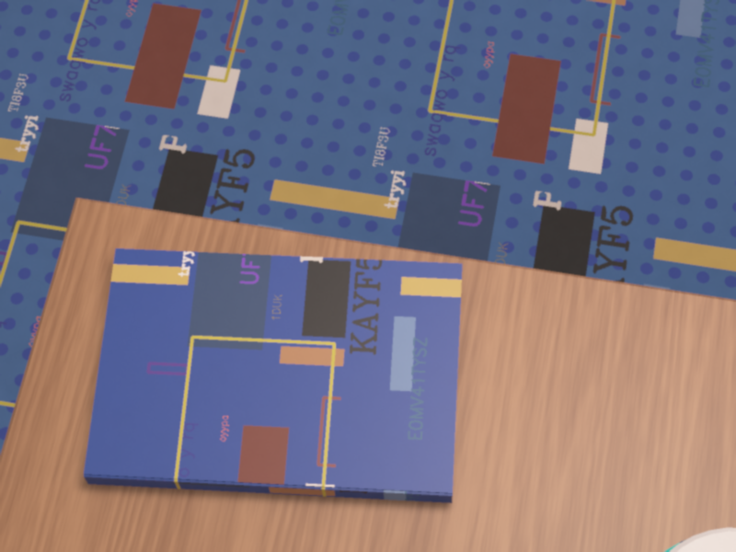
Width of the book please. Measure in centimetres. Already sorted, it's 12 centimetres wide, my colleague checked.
12 centimetres
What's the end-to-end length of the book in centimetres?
17.3 centimetres end to end.
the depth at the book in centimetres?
77.8 centimetres from the camera.
